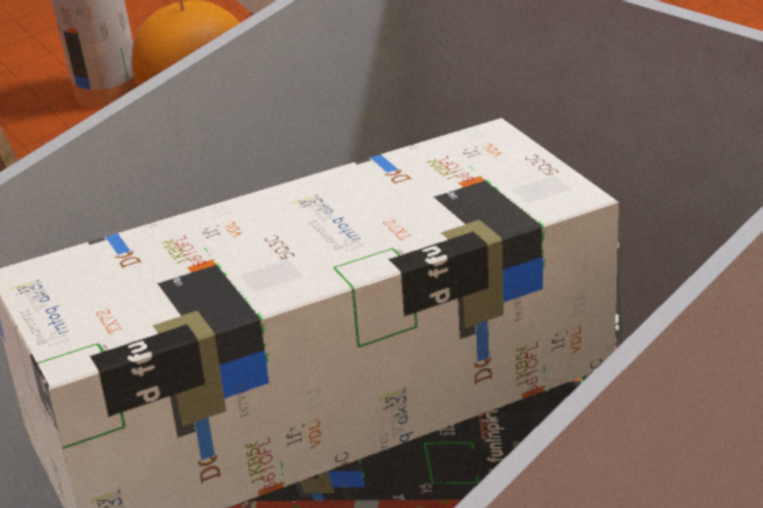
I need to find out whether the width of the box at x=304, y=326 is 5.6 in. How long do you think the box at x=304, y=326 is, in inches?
I'd say 8.7 in.
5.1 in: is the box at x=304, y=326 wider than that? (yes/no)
No.
